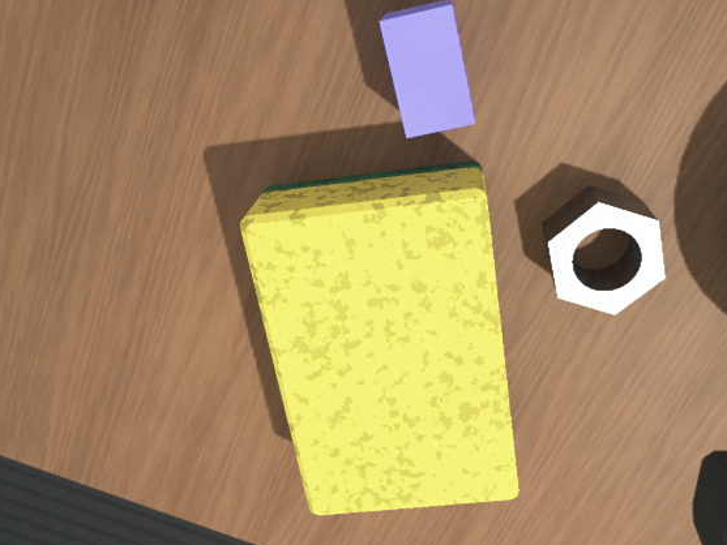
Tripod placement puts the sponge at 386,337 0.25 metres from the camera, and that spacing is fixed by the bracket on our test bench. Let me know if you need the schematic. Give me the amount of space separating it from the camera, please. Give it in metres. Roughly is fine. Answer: 0.25 metres
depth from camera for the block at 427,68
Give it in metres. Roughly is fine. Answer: around 0.22 metres
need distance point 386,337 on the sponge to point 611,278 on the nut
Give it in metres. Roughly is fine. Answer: around 0.08 metres
